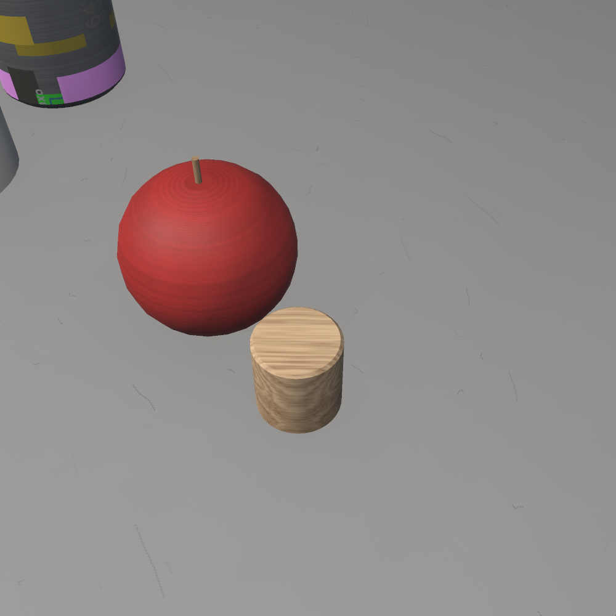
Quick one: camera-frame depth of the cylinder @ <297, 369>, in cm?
23.1
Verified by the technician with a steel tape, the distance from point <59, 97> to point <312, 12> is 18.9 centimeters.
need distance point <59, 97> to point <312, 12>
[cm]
18.9
